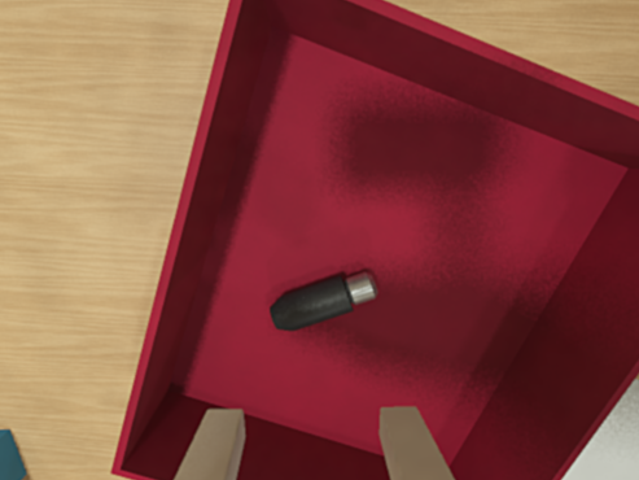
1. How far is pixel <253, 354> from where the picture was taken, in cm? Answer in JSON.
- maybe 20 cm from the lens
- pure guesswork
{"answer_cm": 19.4}
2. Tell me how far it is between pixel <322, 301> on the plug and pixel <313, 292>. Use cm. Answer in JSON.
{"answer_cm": 0.6}
